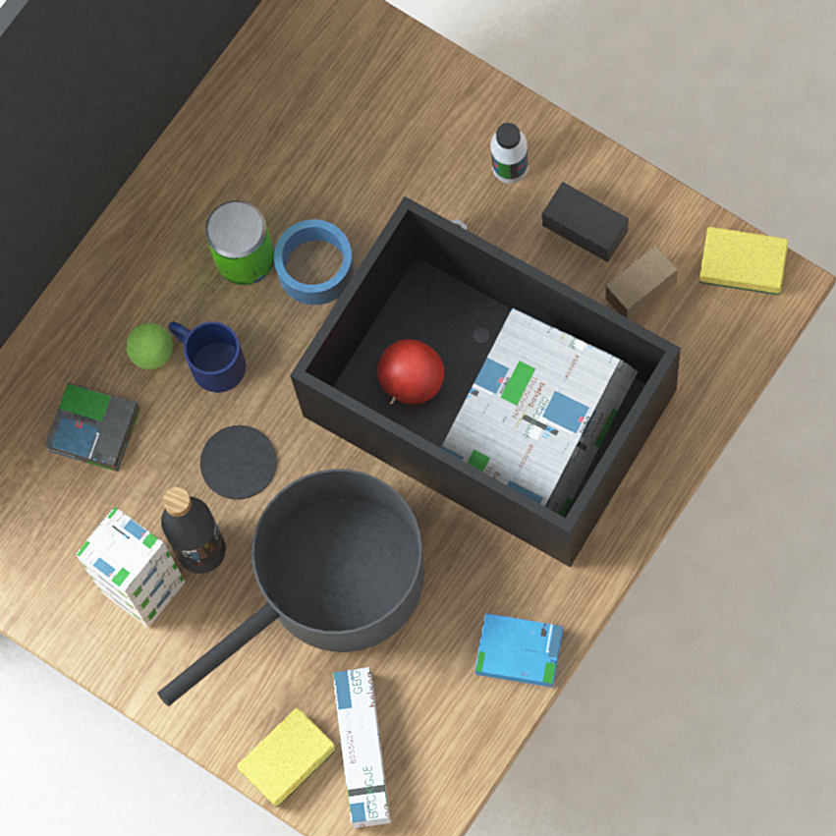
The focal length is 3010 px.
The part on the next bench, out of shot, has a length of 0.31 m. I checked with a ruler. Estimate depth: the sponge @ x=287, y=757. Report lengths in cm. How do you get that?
Real size ≈ 9.9 cm
Edges: (256, 787), (316, 727)
Apparent size = √((316 - 256)² + (787 - 727)²) = 85 px
Depth = focal length × real size / apparent size = 3010 × 9.9 / 85 = 350.6 cm
